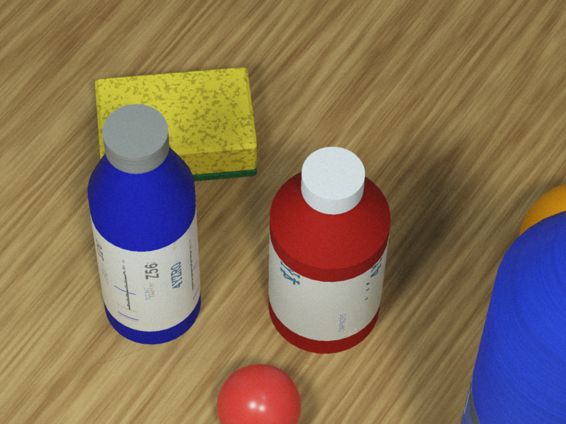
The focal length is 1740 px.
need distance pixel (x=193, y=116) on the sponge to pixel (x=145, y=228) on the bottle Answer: Around 0.151 m.
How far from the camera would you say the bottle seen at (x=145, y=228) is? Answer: Around 0.822 m.
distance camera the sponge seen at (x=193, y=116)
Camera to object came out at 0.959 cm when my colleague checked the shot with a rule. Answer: That 0.959 cm doesn't fit this picture. I'd estimate 0.959 m.
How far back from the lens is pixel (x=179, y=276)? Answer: Around 0.87 m.
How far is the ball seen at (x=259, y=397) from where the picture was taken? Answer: Around 0.857 m.
